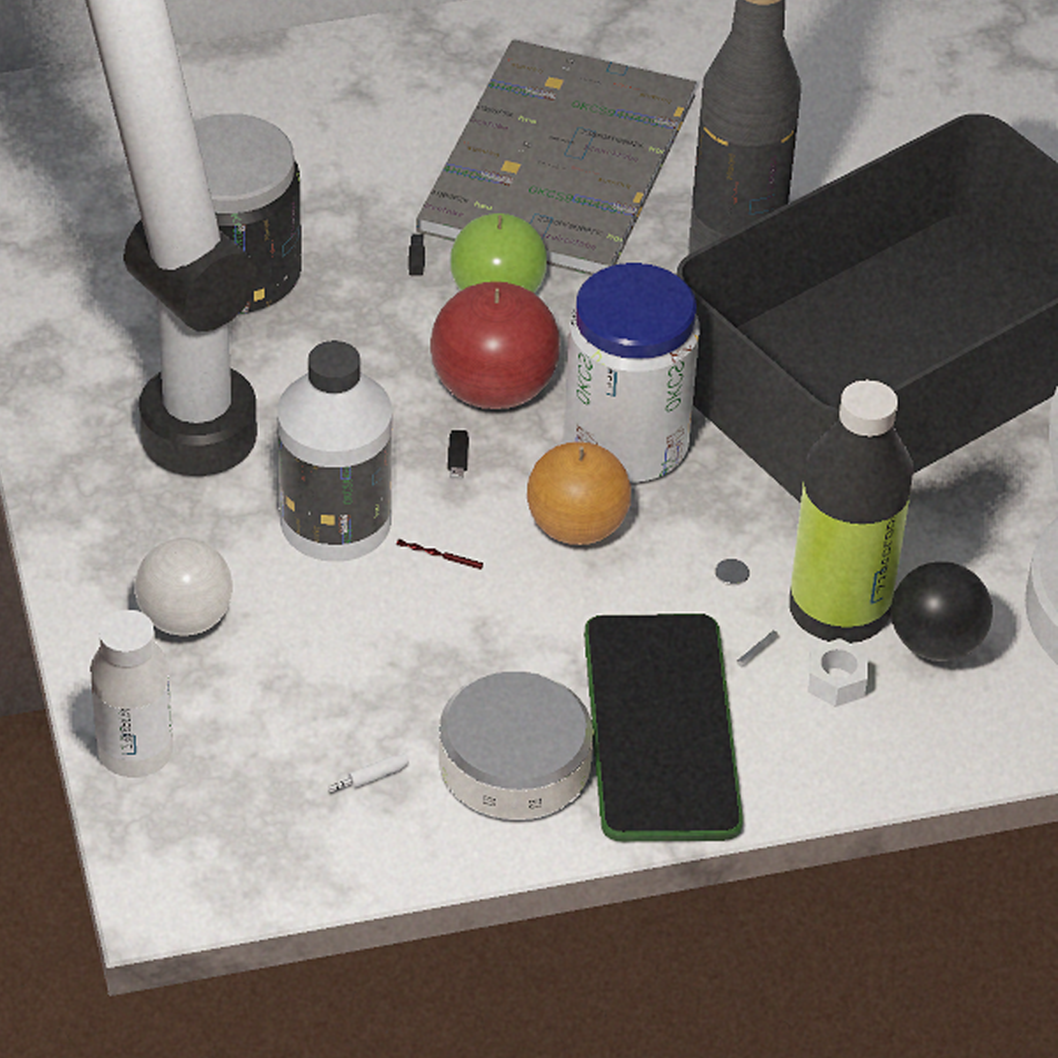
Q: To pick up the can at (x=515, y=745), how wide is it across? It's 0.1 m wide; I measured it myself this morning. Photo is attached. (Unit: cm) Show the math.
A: Physical span = 10.0 cm (as stated)
There's nothing to calculate: the width is 10.0 cm.
